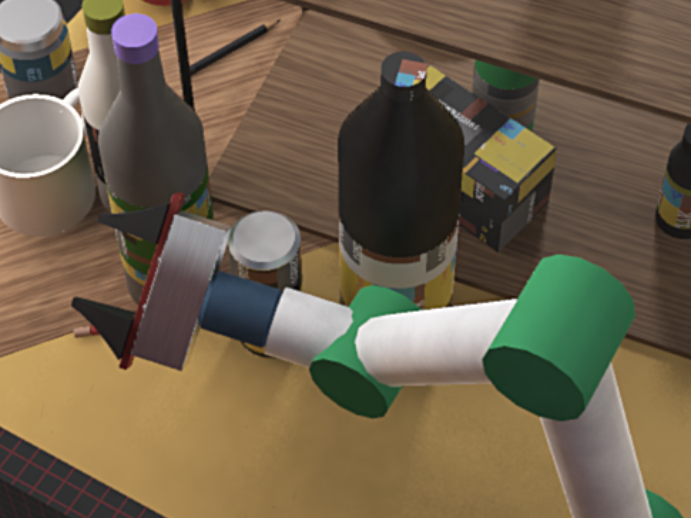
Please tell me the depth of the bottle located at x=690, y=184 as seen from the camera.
Roughly 129.7 centimetres from the viewpoint.
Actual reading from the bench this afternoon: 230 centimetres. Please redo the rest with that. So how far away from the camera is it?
That's 230 centimetres.
